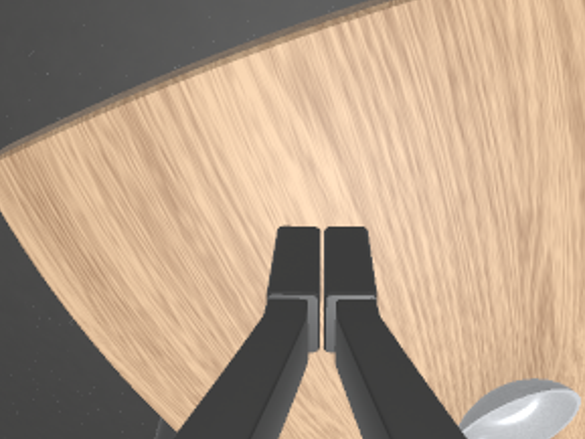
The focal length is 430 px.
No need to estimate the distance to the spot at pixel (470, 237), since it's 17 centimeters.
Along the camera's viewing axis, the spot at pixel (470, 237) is 17 centimeters out.
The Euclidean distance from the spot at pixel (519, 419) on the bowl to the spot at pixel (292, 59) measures 27 centimeters.
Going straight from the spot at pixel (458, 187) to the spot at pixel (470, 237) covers 3 centimeters.
